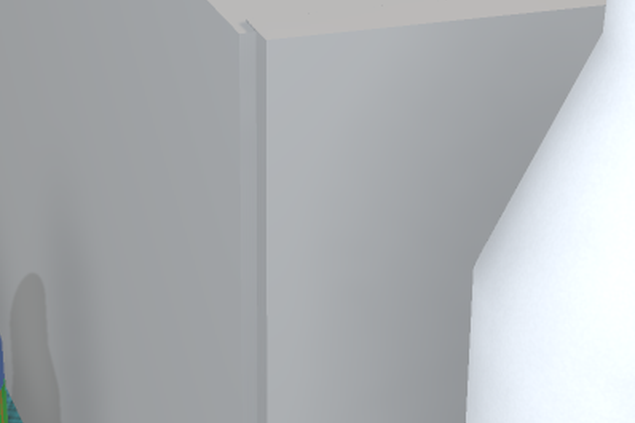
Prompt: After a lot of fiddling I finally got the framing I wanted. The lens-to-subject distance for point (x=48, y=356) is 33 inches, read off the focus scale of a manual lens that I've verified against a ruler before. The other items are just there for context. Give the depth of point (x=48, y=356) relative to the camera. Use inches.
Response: 33 inches.

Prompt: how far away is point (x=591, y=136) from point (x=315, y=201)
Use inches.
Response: 3.7 inches.

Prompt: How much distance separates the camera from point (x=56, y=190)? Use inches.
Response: 30.5 inches.

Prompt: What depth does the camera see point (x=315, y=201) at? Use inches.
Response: 21.5 inches.

